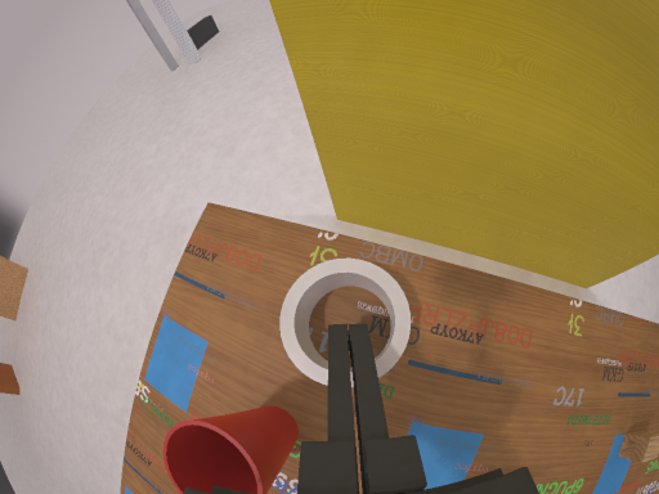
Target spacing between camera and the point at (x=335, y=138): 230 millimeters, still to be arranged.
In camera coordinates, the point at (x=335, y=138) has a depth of 568 millimeters.
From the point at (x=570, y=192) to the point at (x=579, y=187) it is 28 millimeters.
